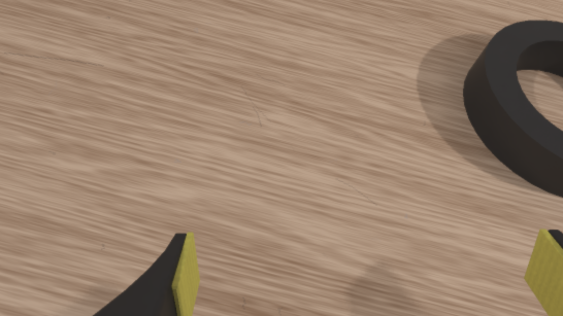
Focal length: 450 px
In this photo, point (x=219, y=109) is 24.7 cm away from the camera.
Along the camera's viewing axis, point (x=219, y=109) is 24.7 cm out.
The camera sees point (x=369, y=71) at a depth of 28.1 cm.
